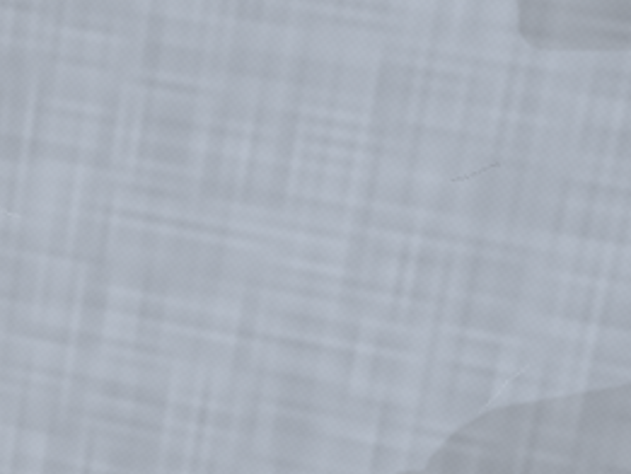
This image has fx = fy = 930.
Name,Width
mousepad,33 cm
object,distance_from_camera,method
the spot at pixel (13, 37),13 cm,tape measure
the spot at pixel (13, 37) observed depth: 13 cm
